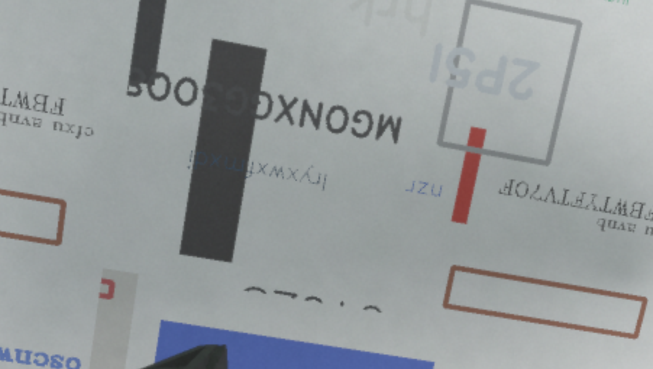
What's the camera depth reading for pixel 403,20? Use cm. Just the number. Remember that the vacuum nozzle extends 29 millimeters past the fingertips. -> 14.4
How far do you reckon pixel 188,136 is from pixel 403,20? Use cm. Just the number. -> 4.8
